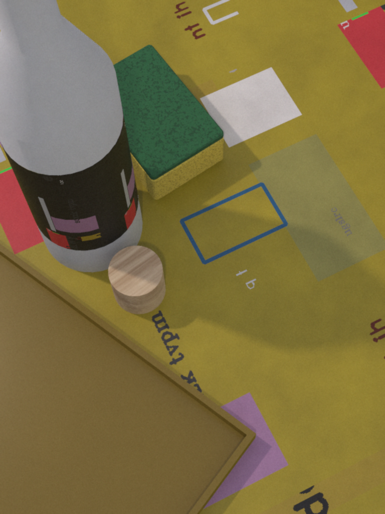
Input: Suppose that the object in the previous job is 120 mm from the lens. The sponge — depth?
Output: Around 662 mm
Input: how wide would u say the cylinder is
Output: Around 36 mm
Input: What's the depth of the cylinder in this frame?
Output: Around 616 mm
